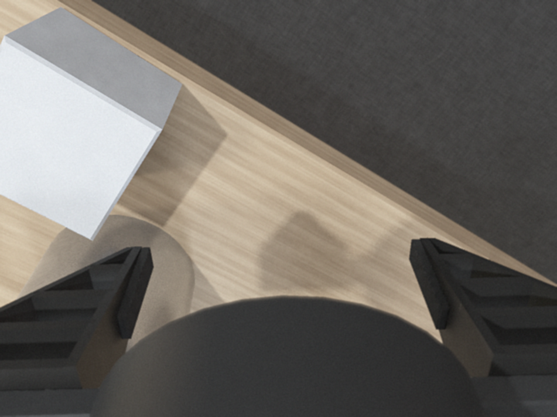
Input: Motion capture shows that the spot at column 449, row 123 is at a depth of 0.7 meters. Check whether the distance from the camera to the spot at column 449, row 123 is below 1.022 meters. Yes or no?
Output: yes
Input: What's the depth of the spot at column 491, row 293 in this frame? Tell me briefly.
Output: It's 0.079 meters away.
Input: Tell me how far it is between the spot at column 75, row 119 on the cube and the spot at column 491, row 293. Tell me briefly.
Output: I get 0.107 meters.
